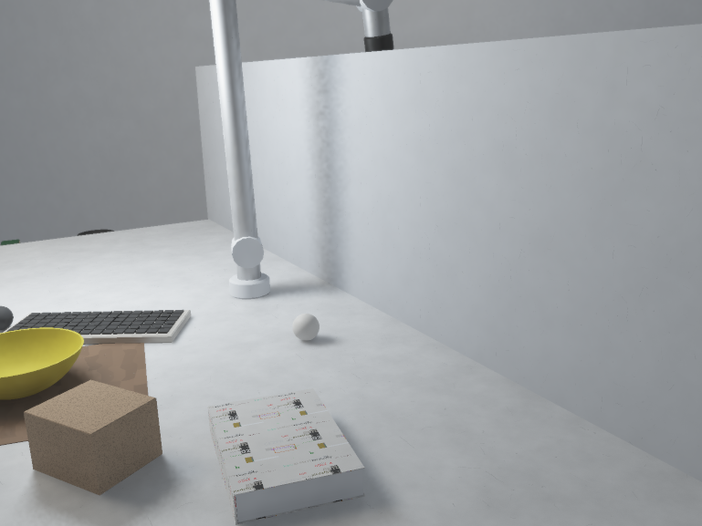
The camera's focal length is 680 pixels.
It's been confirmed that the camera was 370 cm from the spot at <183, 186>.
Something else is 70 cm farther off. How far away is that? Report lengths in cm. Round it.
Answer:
440
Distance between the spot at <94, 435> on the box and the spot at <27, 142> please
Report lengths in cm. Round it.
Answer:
389
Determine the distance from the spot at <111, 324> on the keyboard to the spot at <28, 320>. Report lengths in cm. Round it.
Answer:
16
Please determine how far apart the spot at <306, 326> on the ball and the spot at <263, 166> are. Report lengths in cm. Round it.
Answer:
66
